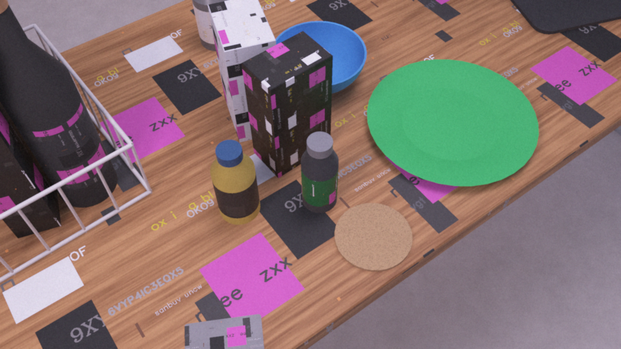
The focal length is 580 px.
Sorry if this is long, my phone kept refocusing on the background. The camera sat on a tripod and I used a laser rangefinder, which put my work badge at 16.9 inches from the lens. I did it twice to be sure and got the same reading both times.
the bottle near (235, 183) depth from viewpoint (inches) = 26.1
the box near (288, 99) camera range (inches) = 26.4
